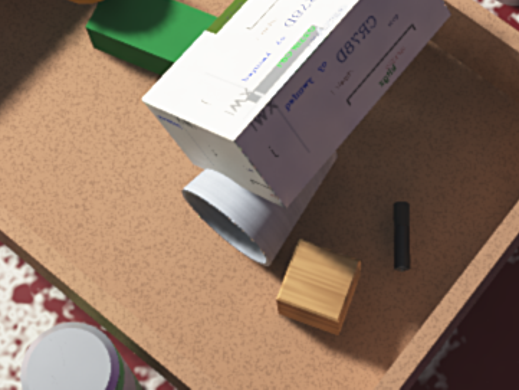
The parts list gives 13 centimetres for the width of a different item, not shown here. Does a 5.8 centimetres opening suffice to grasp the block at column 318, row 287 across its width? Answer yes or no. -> yes
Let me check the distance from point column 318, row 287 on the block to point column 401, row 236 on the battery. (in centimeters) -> 7.3 centimetres
